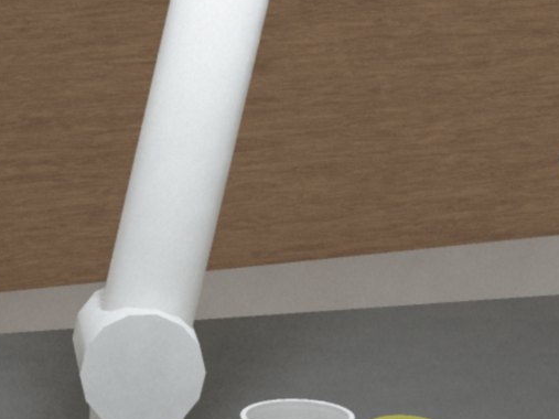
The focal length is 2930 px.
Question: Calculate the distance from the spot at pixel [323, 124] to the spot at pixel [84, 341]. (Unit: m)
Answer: 4.37 meters.

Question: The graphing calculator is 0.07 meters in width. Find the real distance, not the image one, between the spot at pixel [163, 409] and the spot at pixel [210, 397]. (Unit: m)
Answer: 0.33 meters.

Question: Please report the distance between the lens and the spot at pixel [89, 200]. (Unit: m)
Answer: 6.14 meters.

